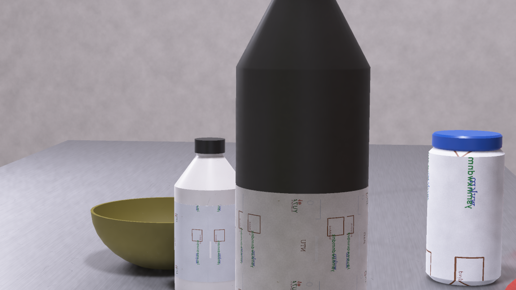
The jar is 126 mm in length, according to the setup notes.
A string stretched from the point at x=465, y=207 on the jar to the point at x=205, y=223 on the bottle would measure 210 mm.
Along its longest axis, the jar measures 126 mm.
